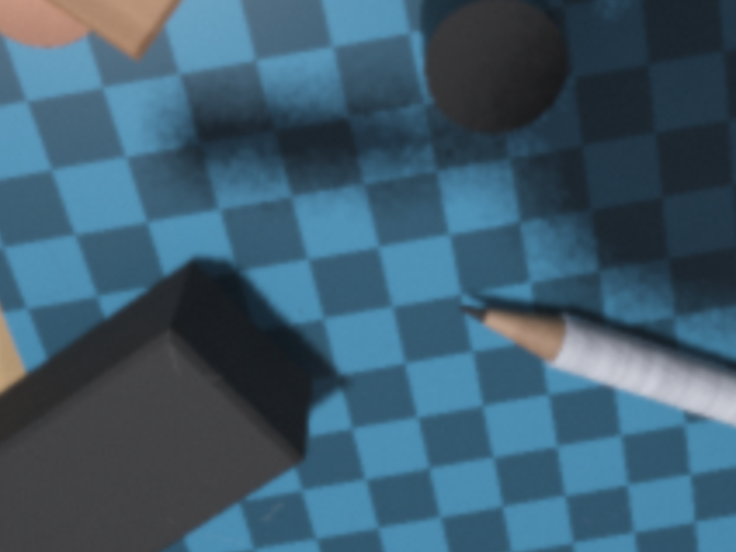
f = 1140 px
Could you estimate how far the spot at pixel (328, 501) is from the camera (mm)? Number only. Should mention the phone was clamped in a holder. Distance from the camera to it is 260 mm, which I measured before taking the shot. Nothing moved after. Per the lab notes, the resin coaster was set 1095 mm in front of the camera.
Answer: 260
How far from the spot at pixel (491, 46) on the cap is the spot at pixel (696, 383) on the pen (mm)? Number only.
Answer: 92
